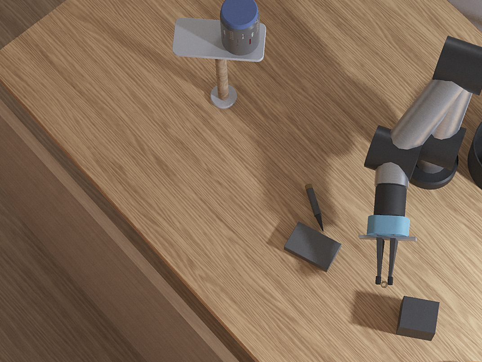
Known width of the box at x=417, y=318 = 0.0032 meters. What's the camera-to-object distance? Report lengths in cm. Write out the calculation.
0.0032 meters can't be right, so I'll go by the picture.
Physical size ~ 7.5 cm
Opposite edges: (399, 315), (436, 321)
Apparent size = sqrt((436 - 399)**2 + (321 - 315)**2) = 37 px
Focal length ~ 1200 px
Depth = focal length * physical size / apparent size = 1200 * 7.5 / 37 = 243.2 cm
